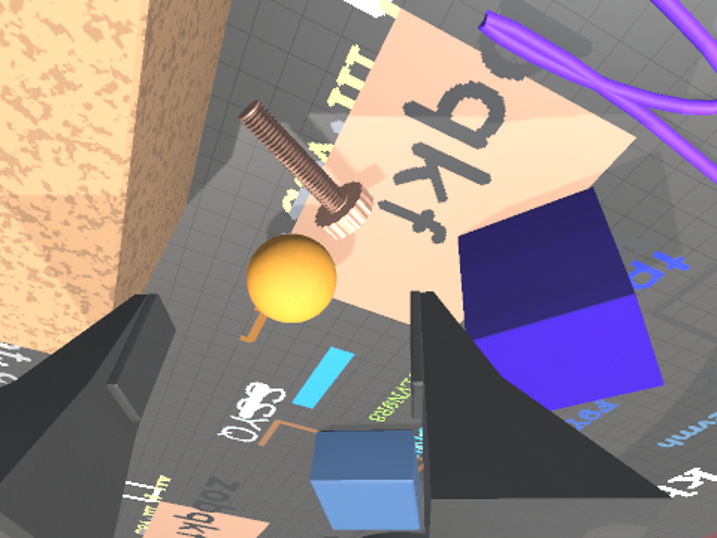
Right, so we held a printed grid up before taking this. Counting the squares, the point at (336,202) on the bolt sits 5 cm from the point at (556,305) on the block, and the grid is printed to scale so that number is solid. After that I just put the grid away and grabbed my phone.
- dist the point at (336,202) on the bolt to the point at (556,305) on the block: 5 cm
